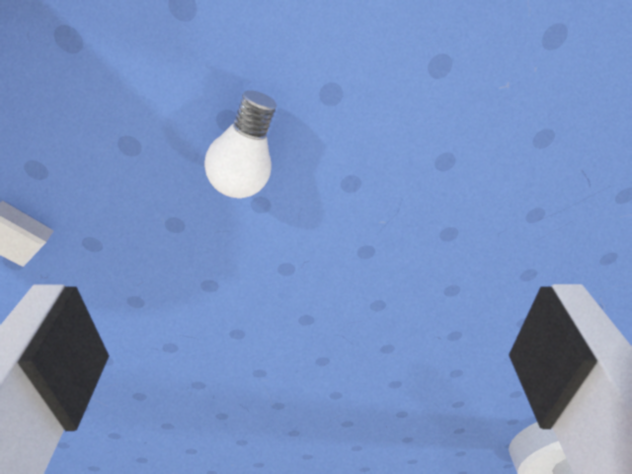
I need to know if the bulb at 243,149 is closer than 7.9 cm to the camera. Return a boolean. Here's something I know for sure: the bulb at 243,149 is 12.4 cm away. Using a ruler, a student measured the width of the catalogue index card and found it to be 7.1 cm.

false

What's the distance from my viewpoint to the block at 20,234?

approx. 14.8 cm

